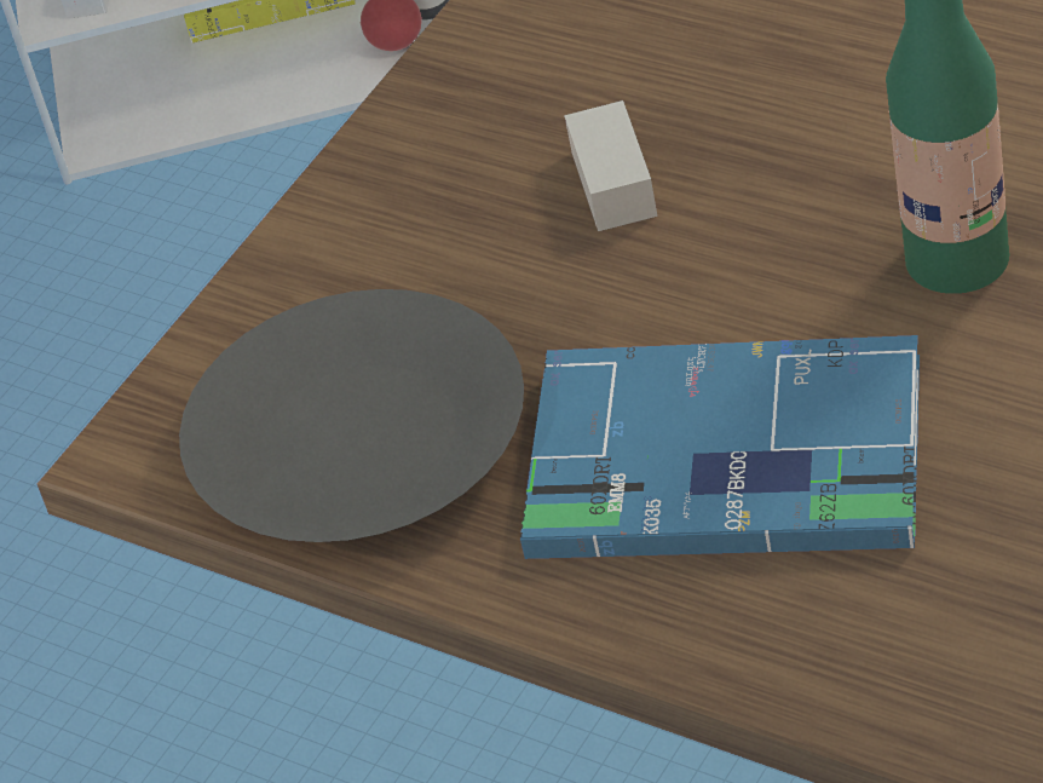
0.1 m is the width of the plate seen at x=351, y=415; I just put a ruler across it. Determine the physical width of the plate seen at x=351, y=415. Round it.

0.1 m.

